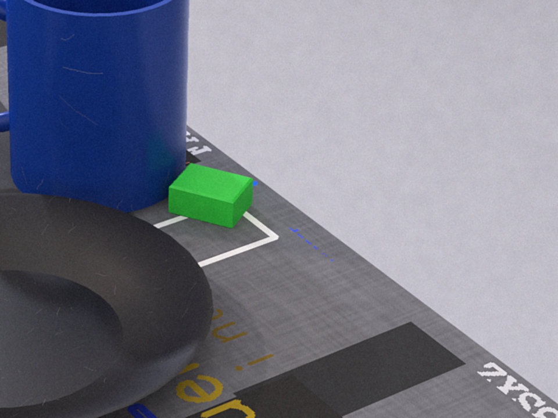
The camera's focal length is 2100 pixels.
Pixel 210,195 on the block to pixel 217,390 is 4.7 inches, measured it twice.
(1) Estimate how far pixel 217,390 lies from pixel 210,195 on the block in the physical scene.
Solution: 4.7 inches
